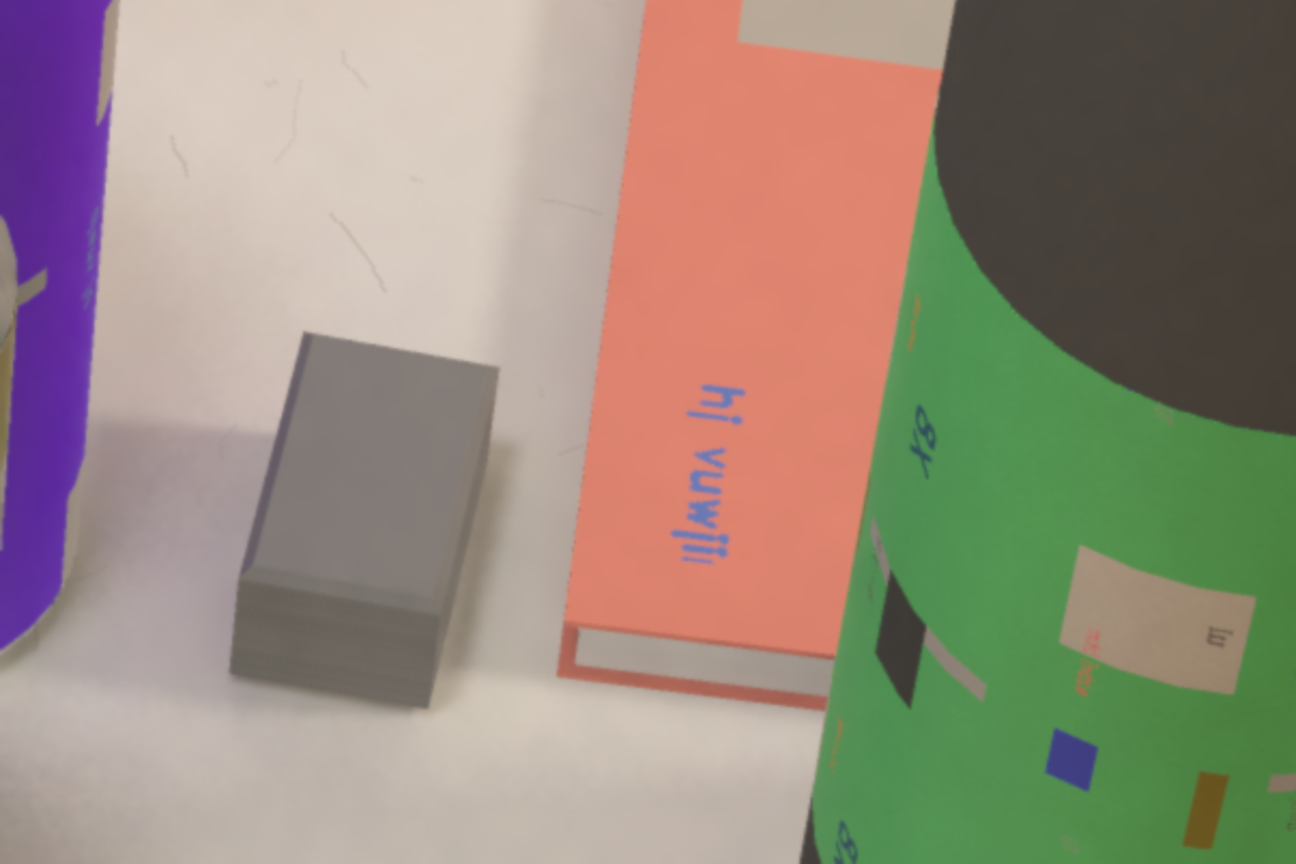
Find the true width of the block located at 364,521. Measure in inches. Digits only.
1
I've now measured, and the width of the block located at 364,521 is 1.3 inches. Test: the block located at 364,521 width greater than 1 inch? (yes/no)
Yes.
